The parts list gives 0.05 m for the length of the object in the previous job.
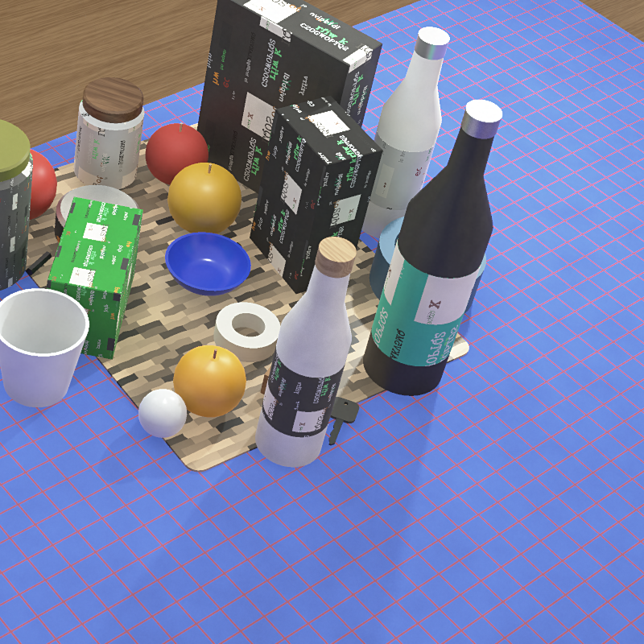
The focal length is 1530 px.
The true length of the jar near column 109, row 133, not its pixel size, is 0.11 m.
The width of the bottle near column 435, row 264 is 0.07 m.
